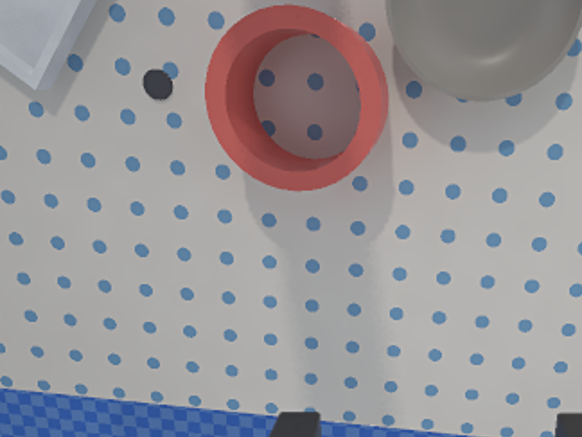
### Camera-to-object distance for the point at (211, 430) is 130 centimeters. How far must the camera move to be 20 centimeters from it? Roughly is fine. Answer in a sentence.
That would be 110 centimeters.

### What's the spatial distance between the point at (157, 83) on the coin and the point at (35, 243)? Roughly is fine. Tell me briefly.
Straight line: 16 centimeters.

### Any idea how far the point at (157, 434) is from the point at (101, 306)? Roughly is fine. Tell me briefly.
103 centimeters

